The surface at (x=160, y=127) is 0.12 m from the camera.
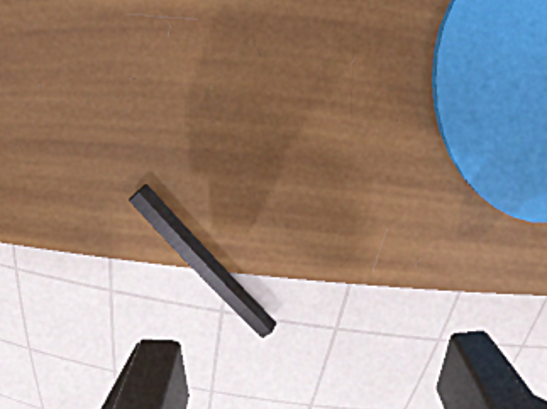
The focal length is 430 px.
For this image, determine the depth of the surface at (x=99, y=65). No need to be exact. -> around 0.11 m
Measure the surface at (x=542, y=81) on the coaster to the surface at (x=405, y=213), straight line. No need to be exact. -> around 0.06 m
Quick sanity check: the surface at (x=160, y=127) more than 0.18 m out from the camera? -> no
